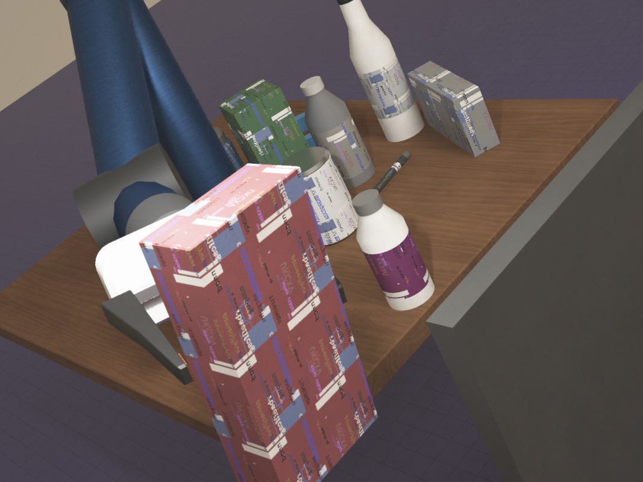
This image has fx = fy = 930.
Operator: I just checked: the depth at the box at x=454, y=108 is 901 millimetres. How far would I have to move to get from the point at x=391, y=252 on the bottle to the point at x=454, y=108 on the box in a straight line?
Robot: about 228 millimetres
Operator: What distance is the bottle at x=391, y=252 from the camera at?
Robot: about 735 millimetres
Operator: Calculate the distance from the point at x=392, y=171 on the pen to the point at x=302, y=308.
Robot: about 592 millimetres
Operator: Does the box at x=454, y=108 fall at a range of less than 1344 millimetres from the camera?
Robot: yes
